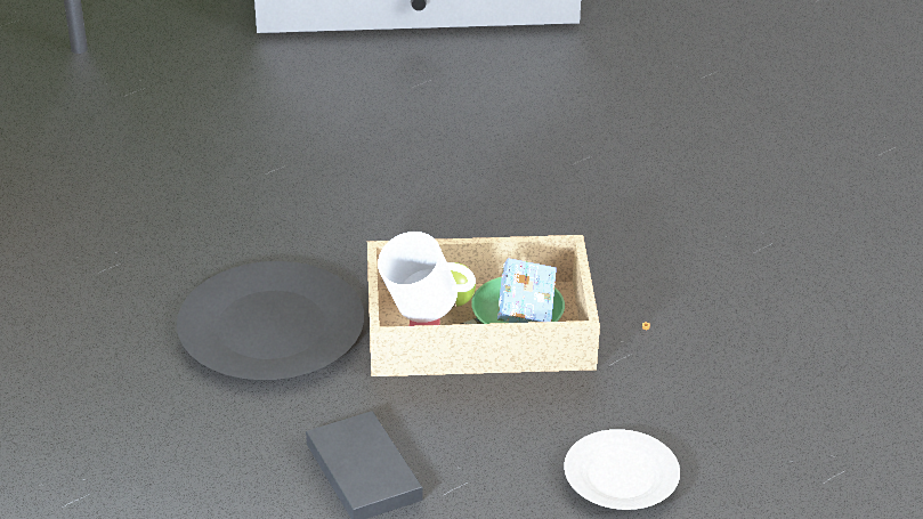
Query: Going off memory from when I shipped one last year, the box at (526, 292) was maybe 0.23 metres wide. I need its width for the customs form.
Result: 0.07 metres
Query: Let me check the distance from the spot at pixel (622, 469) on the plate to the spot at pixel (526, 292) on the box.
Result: 0.3 metres
